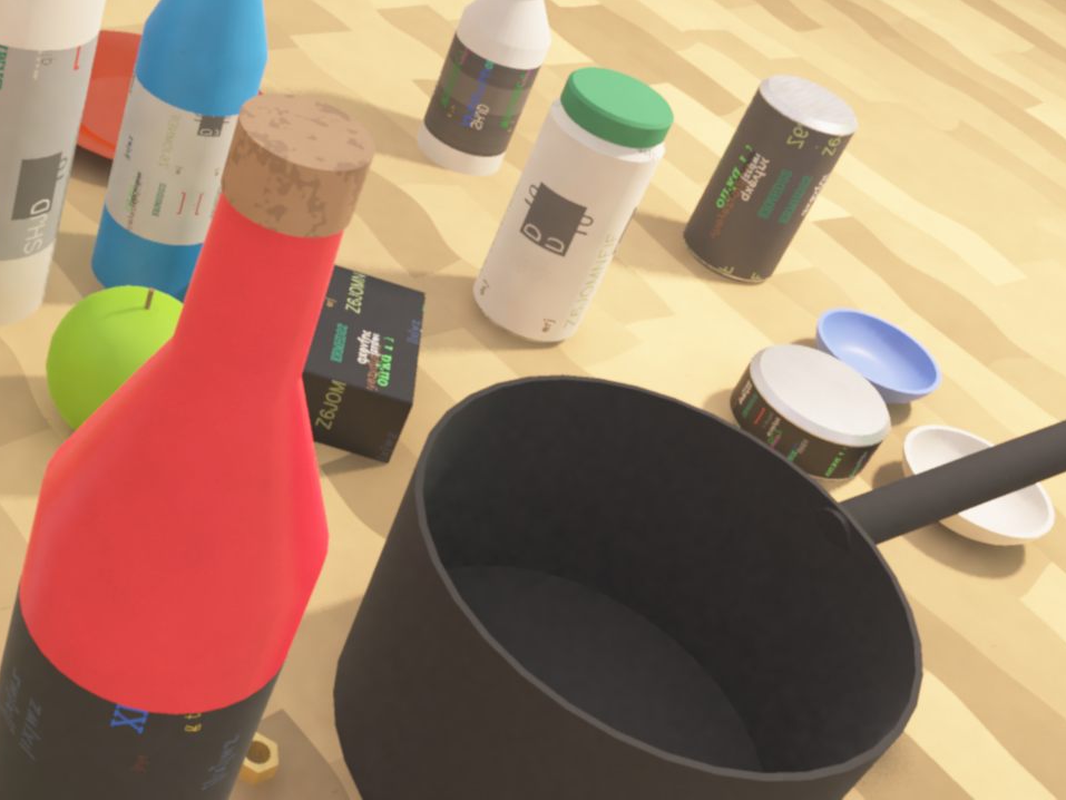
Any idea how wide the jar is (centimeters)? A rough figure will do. 6
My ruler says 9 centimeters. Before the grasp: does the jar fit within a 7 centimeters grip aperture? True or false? False
